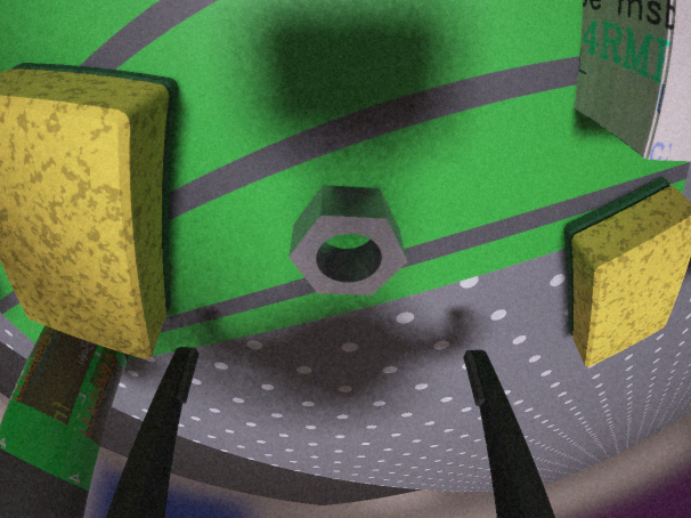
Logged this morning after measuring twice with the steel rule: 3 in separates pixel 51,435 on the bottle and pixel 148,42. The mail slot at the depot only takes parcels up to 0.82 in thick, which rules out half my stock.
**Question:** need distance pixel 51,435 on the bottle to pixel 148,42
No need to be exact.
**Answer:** 3 in.

